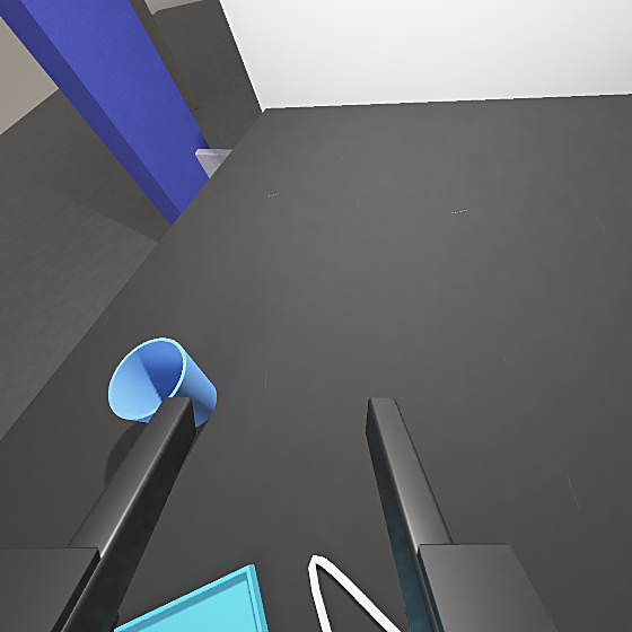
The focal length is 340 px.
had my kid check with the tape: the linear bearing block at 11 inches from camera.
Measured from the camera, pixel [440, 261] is 15 inches away.
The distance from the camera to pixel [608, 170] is 15 inches.
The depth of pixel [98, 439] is 15 inches.
